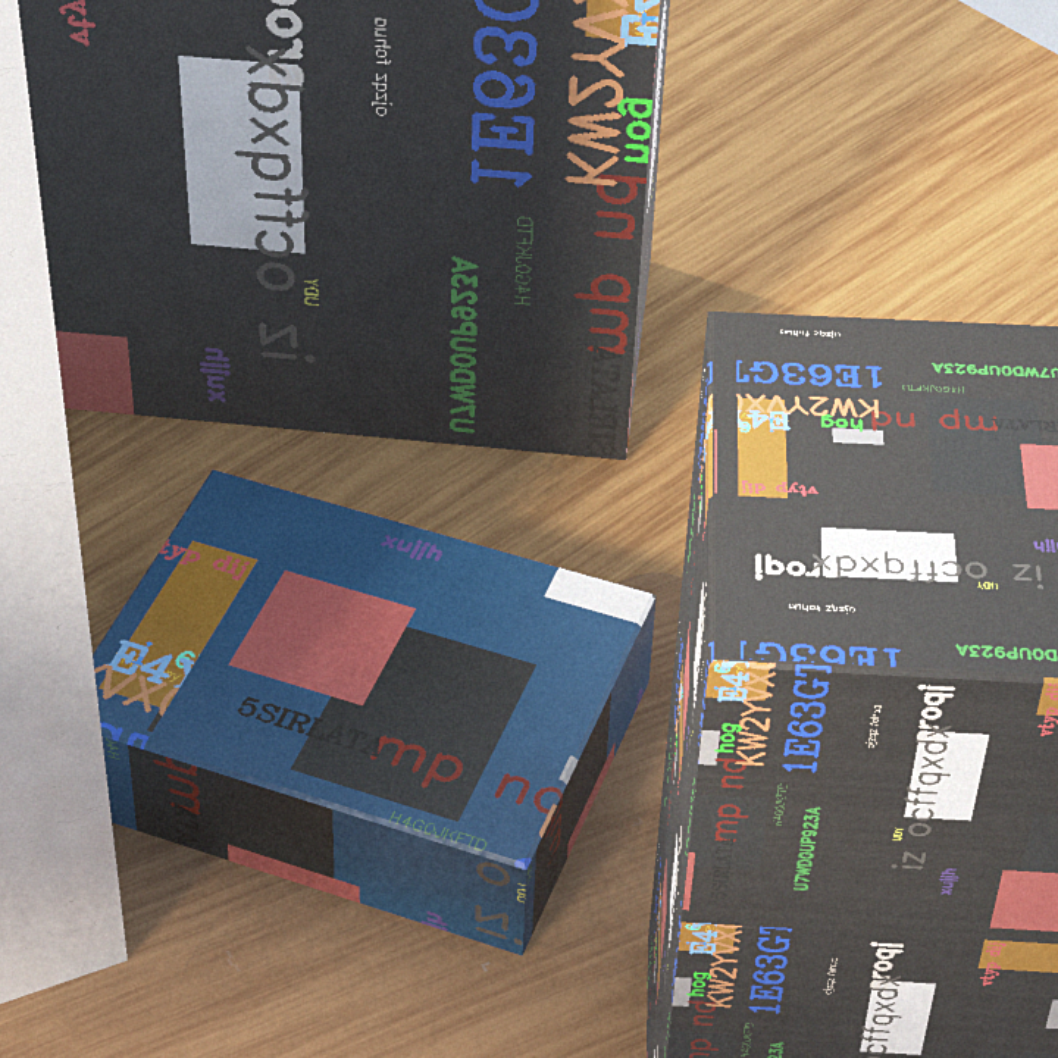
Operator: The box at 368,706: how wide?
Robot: Probably around 94 mm.
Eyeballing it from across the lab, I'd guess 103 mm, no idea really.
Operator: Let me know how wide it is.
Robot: 94 mm or so.
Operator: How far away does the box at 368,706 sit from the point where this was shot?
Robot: 523 mm.
